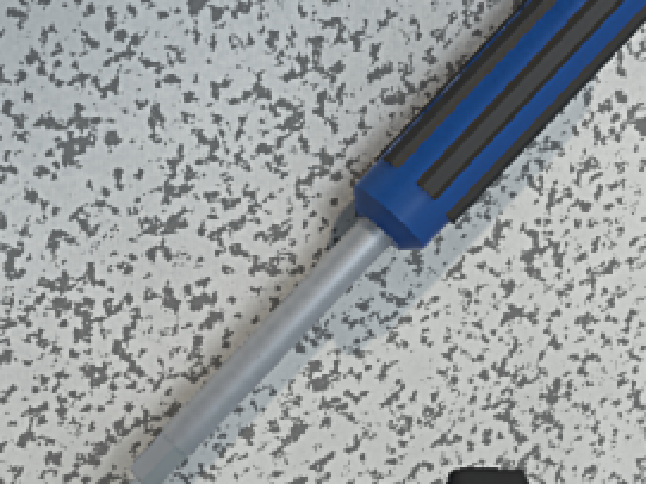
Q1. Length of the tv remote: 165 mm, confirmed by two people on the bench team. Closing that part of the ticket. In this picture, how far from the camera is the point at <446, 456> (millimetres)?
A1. 250 mm or so.

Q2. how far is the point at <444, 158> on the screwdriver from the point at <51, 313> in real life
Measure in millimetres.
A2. I get 79 mm.

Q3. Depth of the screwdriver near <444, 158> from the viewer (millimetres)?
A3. Roughly 203 mm from the viewpoint.

